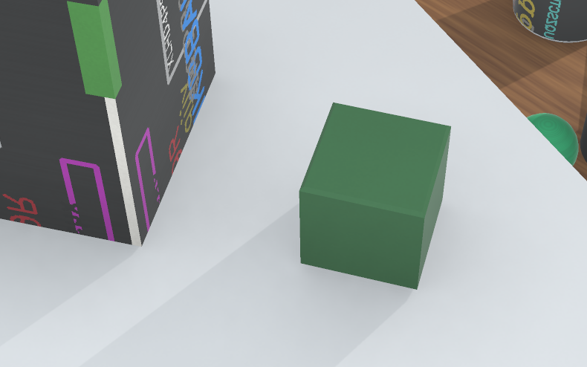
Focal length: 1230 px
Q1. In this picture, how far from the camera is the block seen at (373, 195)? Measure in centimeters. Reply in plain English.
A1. 31.2 cm from the camera.

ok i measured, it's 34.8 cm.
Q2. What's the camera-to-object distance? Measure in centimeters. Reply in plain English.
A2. It's 34.8 cm away.

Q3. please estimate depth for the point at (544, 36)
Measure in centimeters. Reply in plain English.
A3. The camera is 88.4 cm from the point at (544, 36).

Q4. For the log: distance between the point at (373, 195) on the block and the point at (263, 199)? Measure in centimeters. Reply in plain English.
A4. It comes to 5.7 cm.

